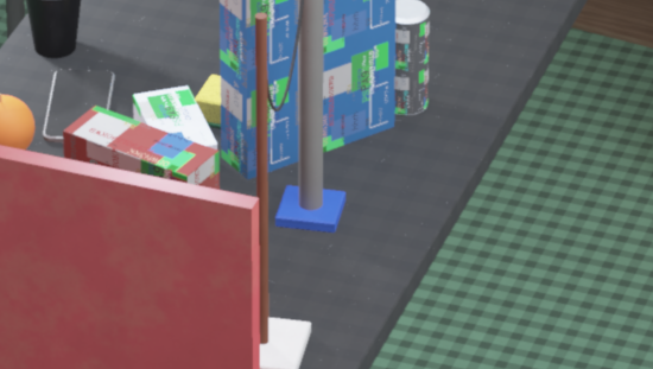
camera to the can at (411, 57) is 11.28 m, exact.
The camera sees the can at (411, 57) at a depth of 11.28 m.
